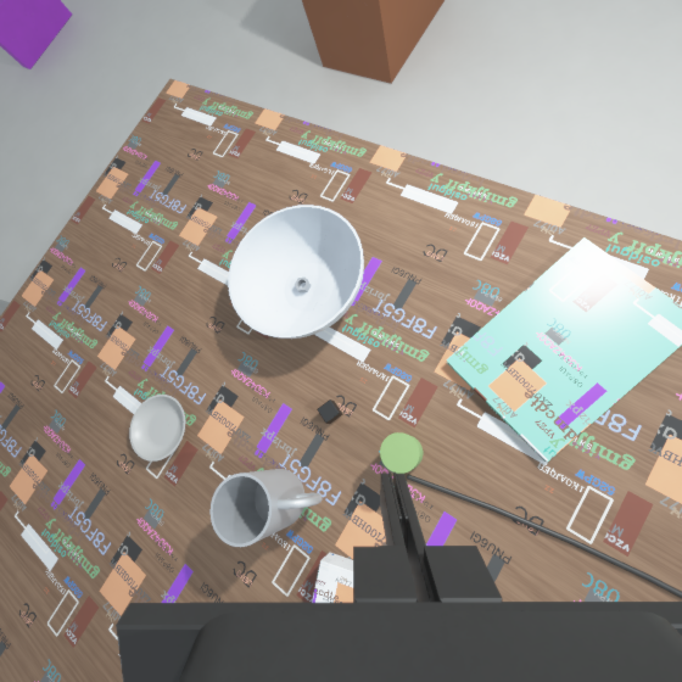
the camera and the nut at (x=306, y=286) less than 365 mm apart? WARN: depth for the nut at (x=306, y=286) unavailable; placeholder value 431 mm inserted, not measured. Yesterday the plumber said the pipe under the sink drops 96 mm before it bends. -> no
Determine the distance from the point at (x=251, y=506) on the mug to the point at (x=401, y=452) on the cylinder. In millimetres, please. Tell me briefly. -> It comes to 208 mm.
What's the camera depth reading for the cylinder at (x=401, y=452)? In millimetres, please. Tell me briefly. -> About 392 mm from the camera.
